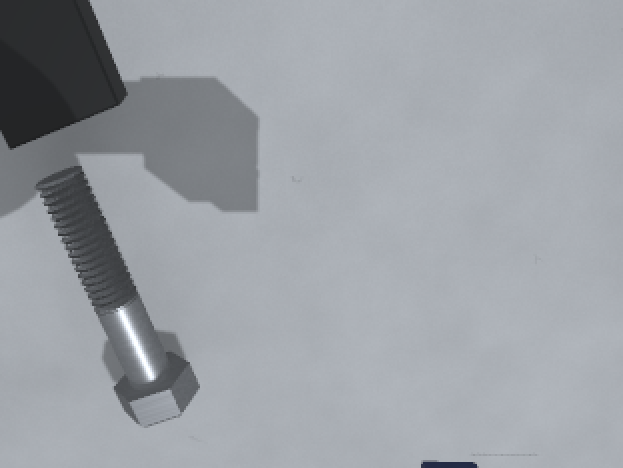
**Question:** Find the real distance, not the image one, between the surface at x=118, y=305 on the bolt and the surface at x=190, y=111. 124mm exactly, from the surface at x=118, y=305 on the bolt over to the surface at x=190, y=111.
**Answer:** 124mm

